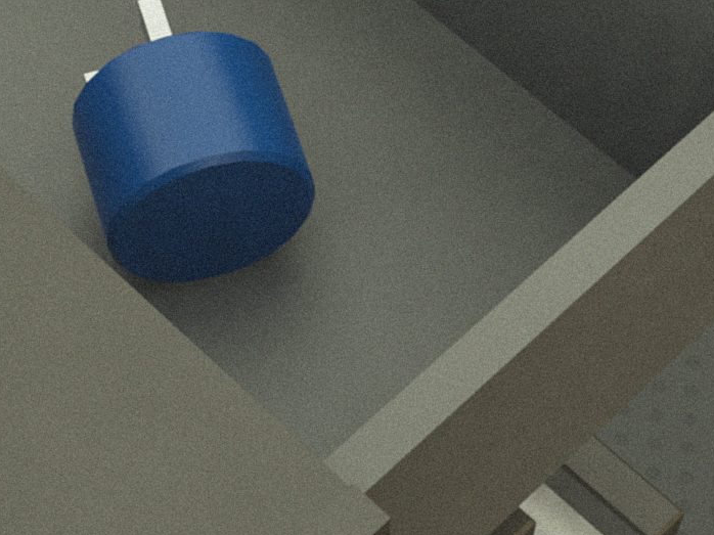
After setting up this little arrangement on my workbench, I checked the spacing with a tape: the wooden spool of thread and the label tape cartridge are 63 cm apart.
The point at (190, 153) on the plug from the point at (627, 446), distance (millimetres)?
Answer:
484 millimetres
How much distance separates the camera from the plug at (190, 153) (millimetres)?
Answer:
396 millimetres
